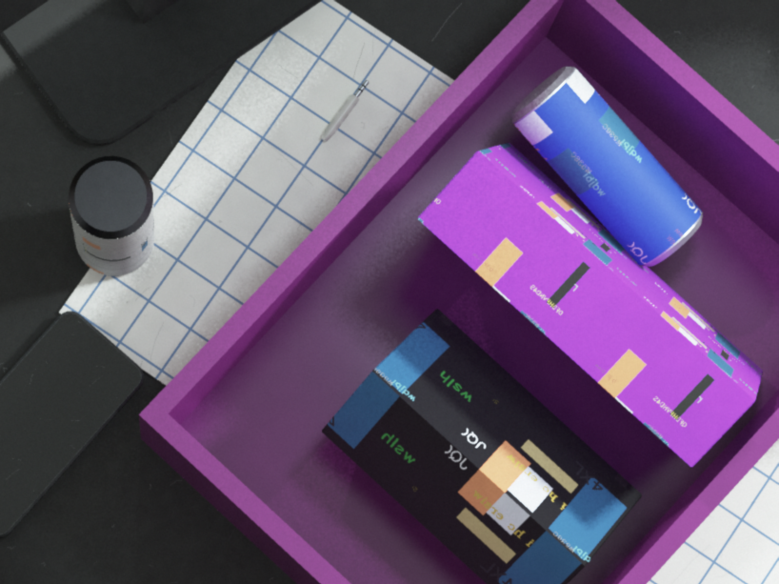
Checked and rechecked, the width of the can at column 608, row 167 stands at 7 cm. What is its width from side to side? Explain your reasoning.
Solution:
Actual size ≈ 7.0 cm, as given
So the width is 7.0 cm.
